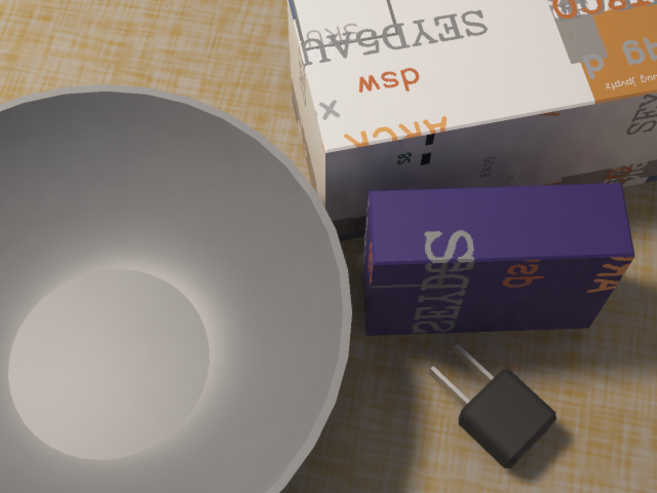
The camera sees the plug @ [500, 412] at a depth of 36.6 centimetres.
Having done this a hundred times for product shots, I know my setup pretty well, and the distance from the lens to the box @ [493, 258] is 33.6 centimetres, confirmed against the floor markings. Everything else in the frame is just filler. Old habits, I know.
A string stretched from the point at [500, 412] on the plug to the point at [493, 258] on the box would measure 6.3 centimetres.
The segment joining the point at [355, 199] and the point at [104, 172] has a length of 9.8 centimetres.
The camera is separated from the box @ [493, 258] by 33.6 centimetres.
